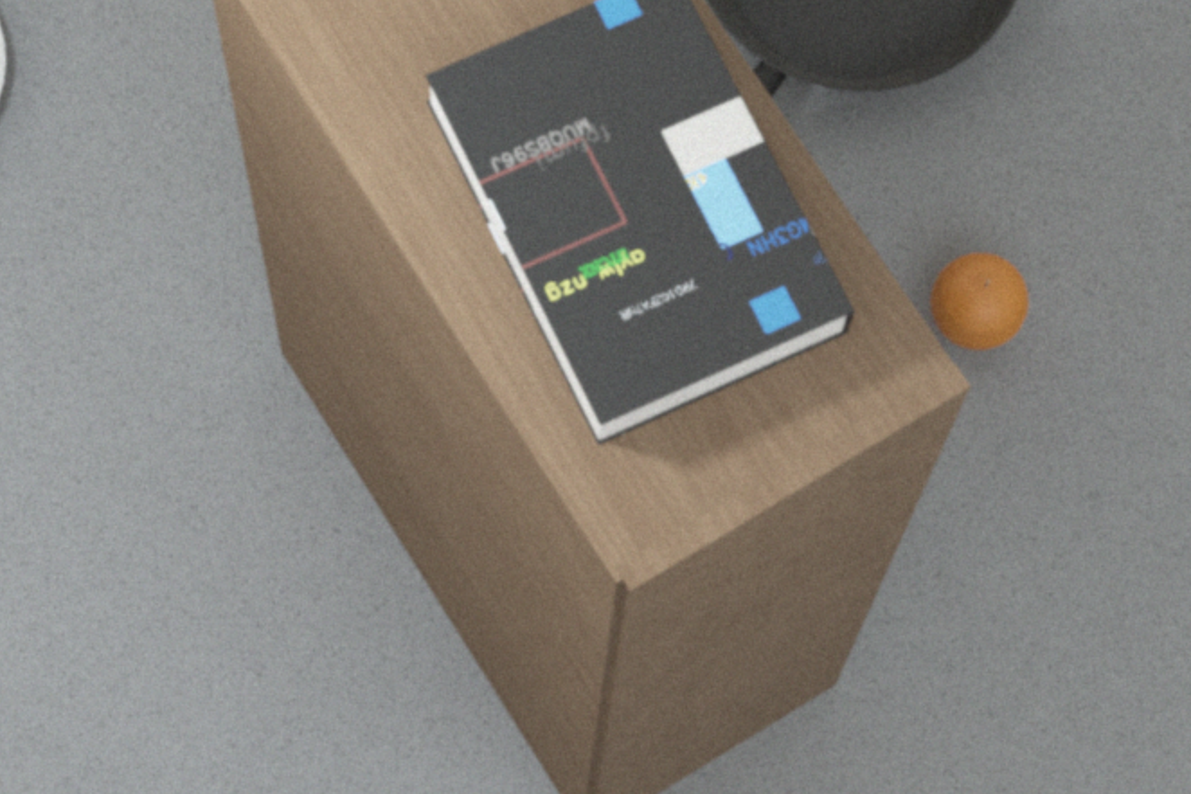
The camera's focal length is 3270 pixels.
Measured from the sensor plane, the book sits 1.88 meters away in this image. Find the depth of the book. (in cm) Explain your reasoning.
Distance ≈ 188.0 cm (from the question)
So the depth is 188.0 cm.
